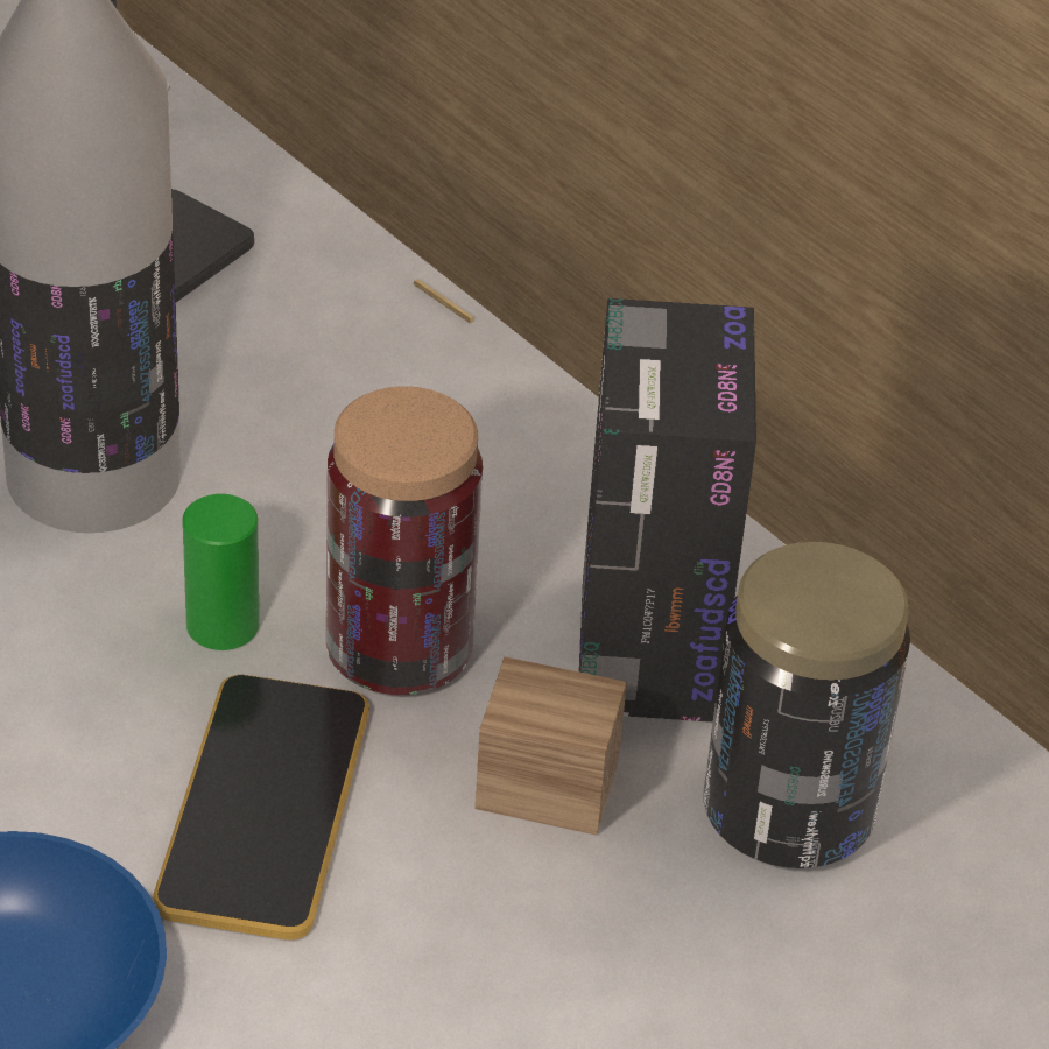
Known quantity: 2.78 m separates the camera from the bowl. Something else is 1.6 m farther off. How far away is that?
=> 4.38 m
